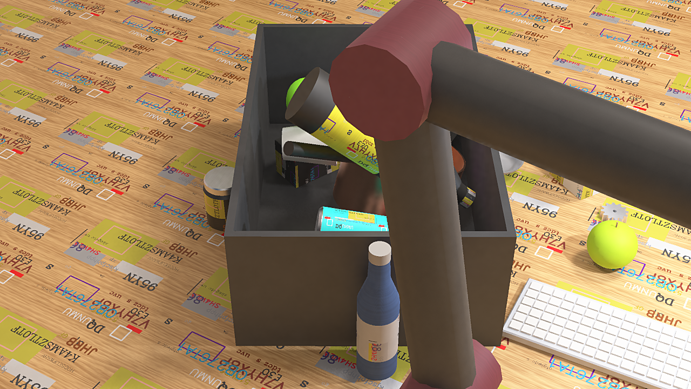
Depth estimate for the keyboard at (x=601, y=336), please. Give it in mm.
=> 1414 millimetres
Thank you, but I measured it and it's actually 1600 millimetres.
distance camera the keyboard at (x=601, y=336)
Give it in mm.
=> 1600 millimetres
